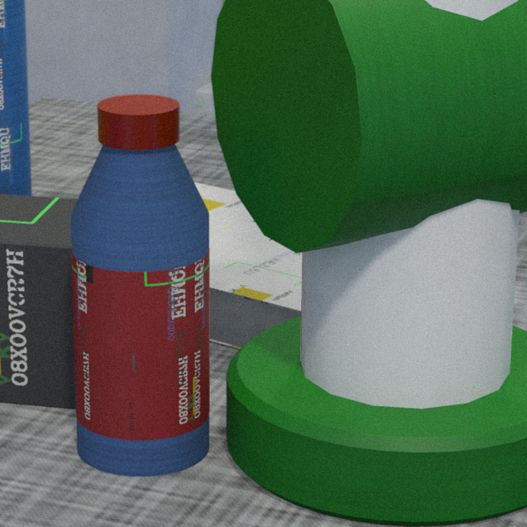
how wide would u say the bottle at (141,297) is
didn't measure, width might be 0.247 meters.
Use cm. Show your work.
Distance ≈ 65.8 cm
Opposite edges: (72, 286), (209, 284)
Span in pixels = sqrt((209 - 72)^2 + (286 - 284)^2) = 137 px
Focal length ≈ 1780 px
True span = distance * span in pixels / focal length = 65.8 * 137 / 1780 = 5.1 cm
